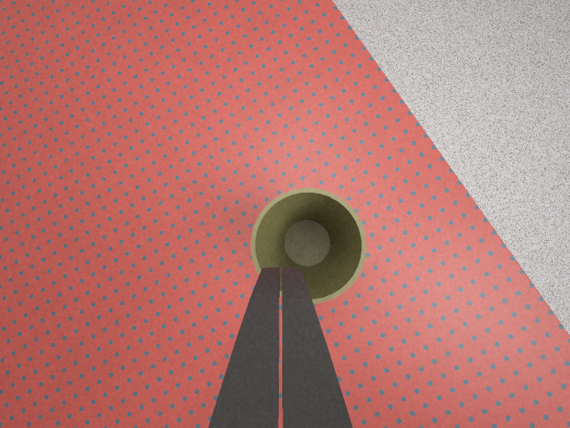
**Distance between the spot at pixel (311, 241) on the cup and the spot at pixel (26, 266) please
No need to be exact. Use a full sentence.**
A straight line from the spot at pixel (311, 241) on the cup to the spot at pixel (26, 266) would be 32 cm long.

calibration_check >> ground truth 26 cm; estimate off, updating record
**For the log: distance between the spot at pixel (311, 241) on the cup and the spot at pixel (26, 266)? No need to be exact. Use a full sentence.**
A straight line from the spot at pixel (311, 241) on the cup to the spot at pixel (26, 266) would be 26 cm long.

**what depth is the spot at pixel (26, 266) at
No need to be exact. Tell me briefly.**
The spot at pixel (26, 266) sits 24 cm from the camera.

